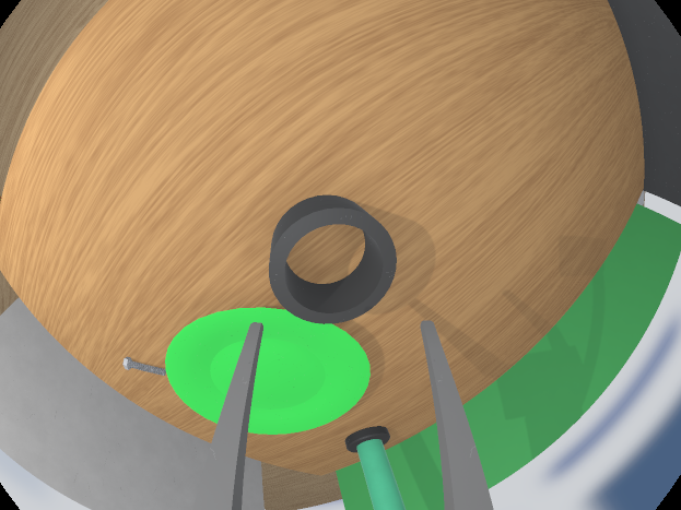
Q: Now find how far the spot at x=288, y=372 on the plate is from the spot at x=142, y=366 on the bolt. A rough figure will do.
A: I'd say 20 cm.
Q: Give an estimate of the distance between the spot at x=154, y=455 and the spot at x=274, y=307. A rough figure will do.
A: About 61 cm.
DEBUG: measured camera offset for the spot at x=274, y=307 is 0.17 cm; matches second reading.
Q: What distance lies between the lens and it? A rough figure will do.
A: Roughly 25 cm. The 0.17 cm figure must have the wrong number or unit.
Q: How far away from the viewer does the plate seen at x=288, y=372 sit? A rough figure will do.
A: Somewhere near 29 cm.
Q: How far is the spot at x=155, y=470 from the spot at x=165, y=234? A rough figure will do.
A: Straight line: 63 cm.
